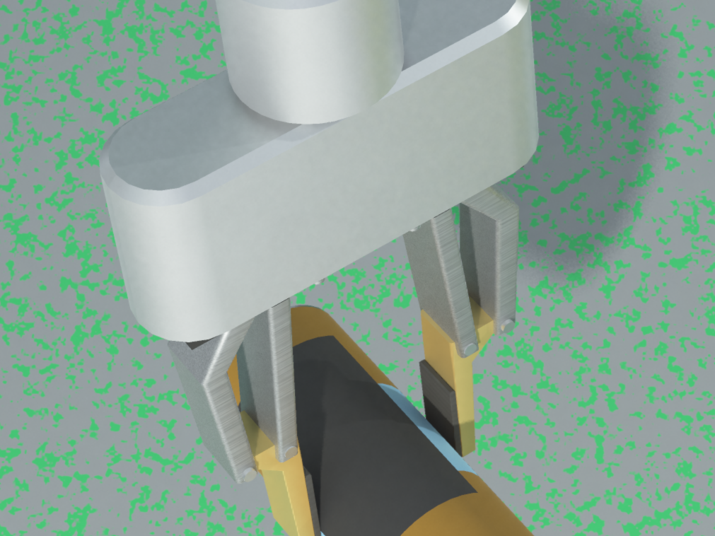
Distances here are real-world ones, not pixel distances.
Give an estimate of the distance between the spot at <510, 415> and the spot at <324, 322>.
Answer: The direct distance between the spot at <510, 415> and the spot at <324, 322> works out to 0.16 m.
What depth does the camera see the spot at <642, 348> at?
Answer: The spot at <642, 348> sits 1.14 m from the camera.
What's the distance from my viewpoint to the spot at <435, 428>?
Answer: The distance between the lens and the spot at <435, 428> is 0.98 m.
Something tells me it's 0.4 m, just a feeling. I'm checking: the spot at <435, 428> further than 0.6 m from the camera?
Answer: yes
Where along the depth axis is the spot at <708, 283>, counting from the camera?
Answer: The z-distance from the camera to the spot at <708, 283> is 1.15 m.
